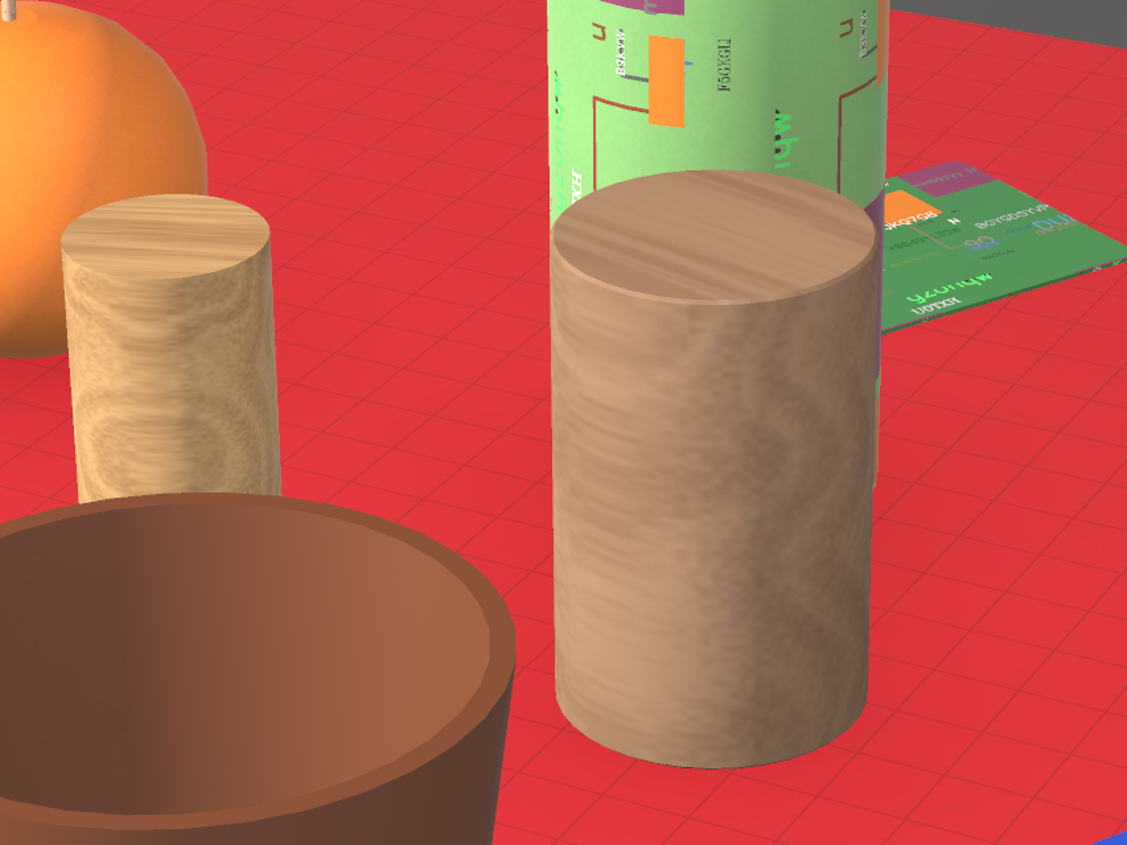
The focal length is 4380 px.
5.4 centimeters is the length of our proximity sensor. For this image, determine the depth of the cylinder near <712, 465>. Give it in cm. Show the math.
Physical size ≈ 8.8 cm
Edge pixels: (714, 169), (714, 769)
Size in pixels = 769 − 169 = 600 px
Distance = focal length × physical size ÷ size in pixels = 4380 × 8.8 ÷ 600 = 64.2 cm
